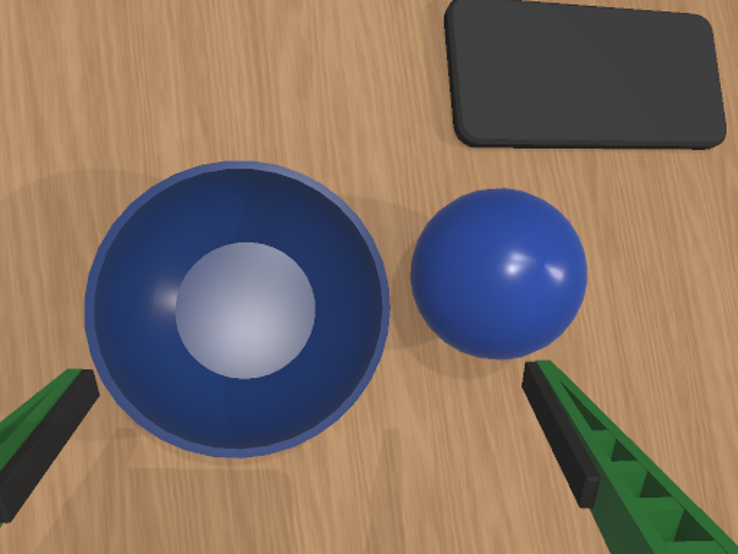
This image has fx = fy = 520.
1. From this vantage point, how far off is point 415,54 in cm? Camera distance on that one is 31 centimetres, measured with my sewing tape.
31
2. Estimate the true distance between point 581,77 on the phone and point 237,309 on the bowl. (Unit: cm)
24.7
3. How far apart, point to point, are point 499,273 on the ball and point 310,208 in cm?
9.7
